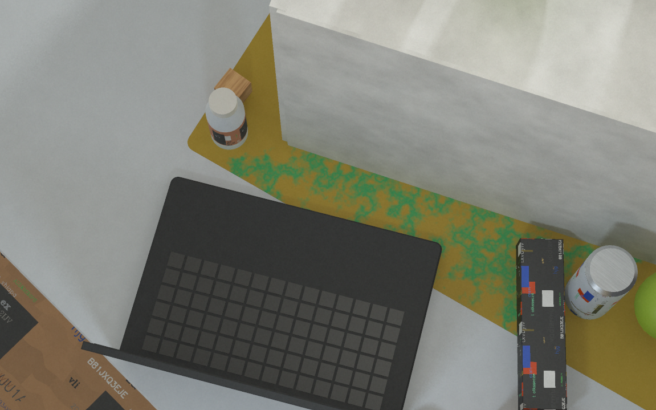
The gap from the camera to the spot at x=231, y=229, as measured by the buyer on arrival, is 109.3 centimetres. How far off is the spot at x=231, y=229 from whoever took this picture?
109.3 centimetres.
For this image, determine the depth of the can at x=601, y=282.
99.2 centimetres.
